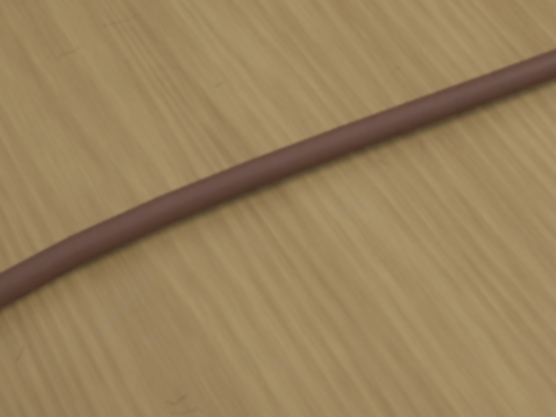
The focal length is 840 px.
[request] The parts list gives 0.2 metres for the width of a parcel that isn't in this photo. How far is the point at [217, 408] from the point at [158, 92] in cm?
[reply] 8.2
